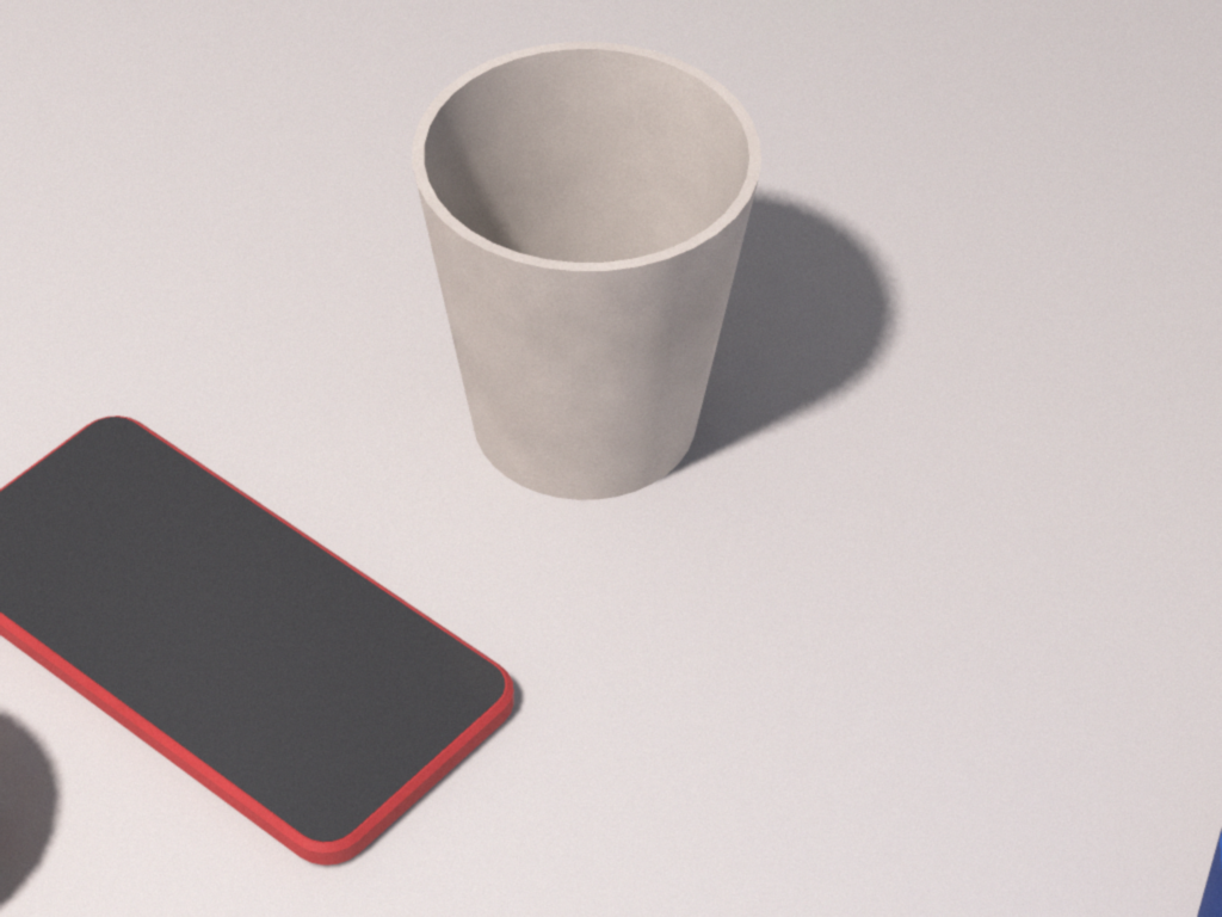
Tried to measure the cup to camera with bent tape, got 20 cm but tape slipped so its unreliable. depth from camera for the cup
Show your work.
Real span ≈ 11.8 cm
Opposite edges: (506, 477), (614, 45)
Span in the image = √((614 − 506)² + (477 − 45)²) = 445 px
Focal length ≈ 2920 px
Distance = focal length × real span / span in the image = 2920 × 11.8 / 445 = 77.4 cm
